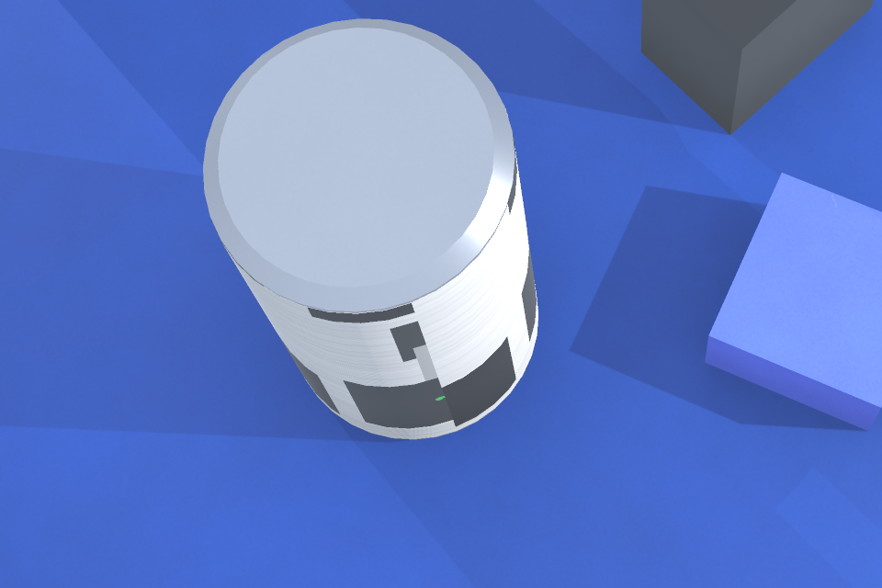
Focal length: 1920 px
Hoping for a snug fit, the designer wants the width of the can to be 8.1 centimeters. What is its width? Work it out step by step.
Depth ≈ 40.6 cm
Endpoints: (228, 252), (523, 209)
Span in pixels = √((523 - 228)² + (252 - 209)²) = 298 px
Actual span = depth · span in pixels / focal length = 40.6 · 298 / 1920 = 6.3 cm
